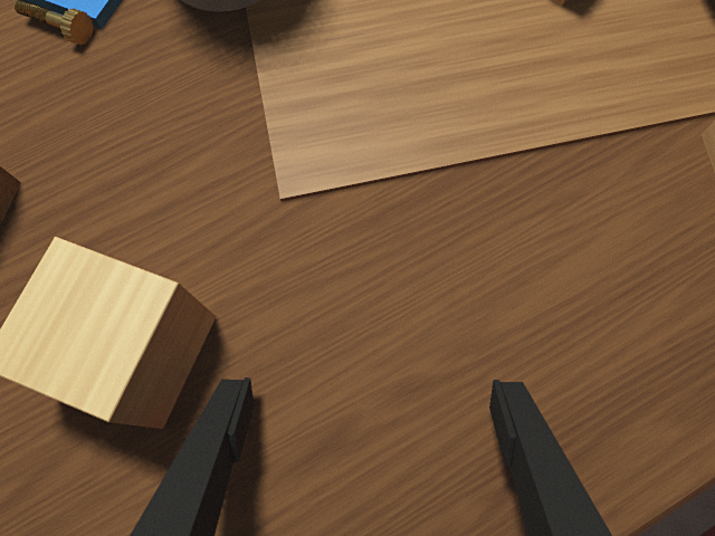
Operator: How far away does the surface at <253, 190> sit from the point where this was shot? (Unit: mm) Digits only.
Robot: 190
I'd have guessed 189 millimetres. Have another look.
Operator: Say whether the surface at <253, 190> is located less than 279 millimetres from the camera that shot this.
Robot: Yes
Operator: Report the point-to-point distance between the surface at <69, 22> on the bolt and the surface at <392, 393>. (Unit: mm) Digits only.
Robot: 173
